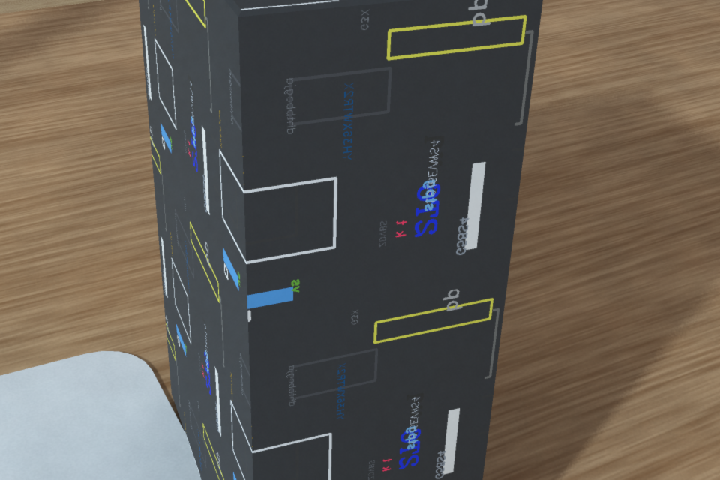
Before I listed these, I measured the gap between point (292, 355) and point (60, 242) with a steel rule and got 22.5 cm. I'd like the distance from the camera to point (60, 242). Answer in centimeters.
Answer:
40.5
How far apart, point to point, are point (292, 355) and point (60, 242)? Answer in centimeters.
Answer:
22.5
